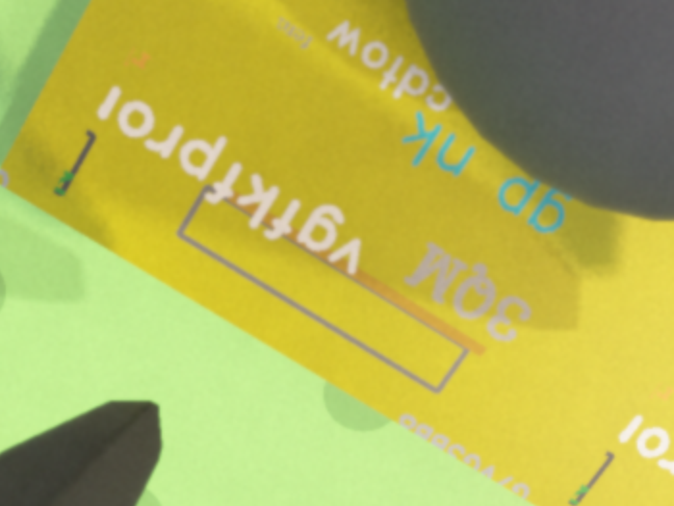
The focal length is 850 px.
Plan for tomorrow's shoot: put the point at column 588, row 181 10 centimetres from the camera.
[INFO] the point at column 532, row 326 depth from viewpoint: 14 centimetres
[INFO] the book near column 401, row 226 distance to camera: 13 centimetres
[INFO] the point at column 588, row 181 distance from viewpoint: 8 centimetres
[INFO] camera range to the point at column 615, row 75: 7 centimetres
